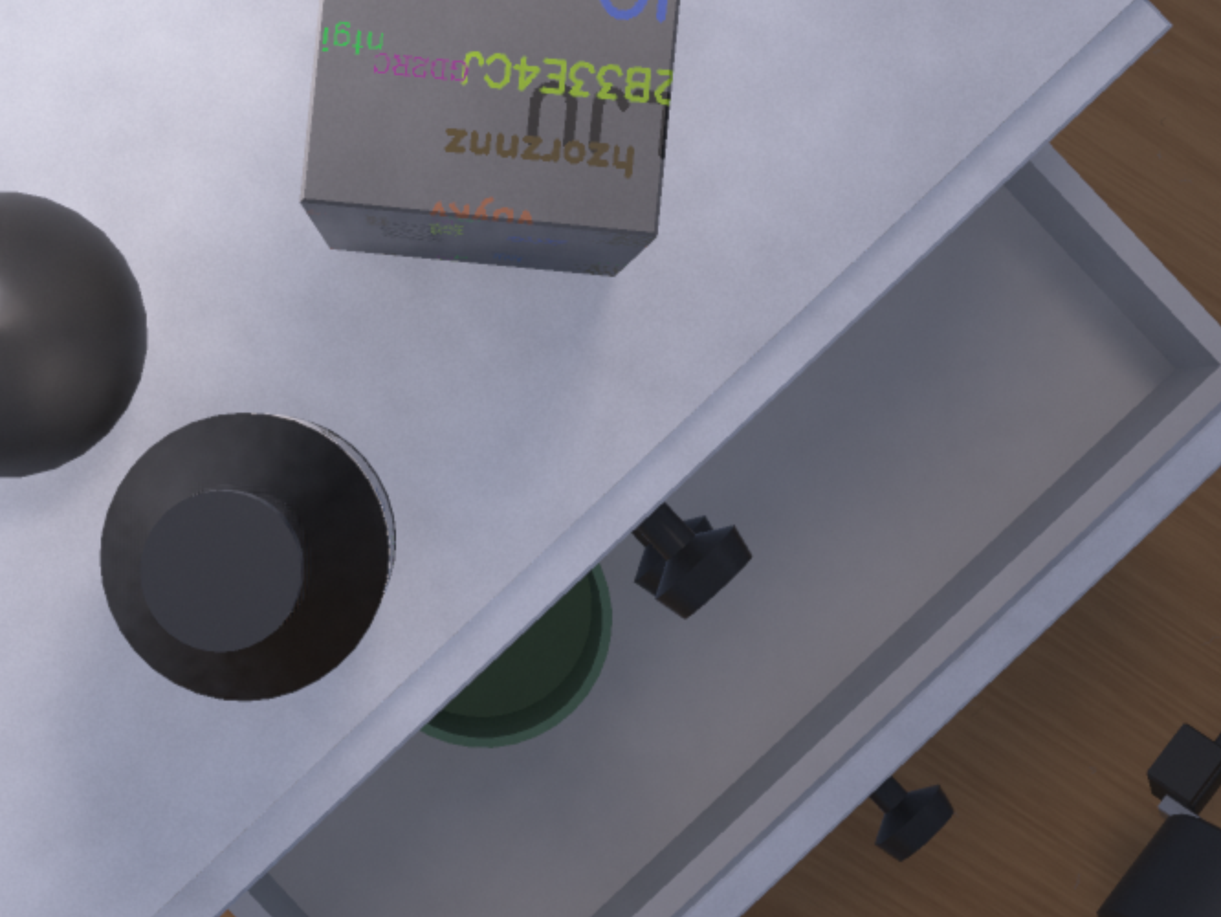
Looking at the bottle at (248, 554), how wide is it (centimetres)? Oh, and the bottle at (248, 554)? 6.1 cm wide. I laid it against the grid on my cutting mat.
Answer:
6.1cm
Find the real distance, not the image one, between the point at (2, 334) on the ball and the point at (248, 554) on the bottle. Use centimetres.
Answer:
About 18.5cm
